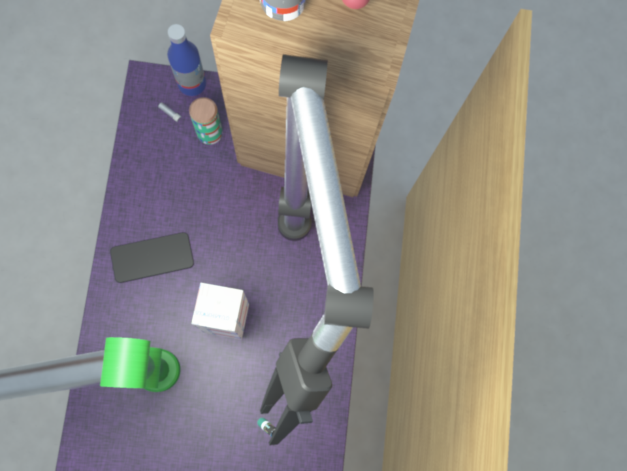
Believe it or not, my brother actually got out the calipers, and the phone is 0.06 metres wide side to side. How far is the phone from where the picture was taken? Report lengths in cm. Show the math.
Actual size ≈ 6.0 cm (your figure)
Opposite edges: (148, 240), (155, 275)
Apparent size = √((155 - 148)² + (275 - 240)²) = 36 px
Focal length ≈ 750 px
Depth = focal length × actual size / apparent size = 750 × 6.0 / 36 = 125.0 cm
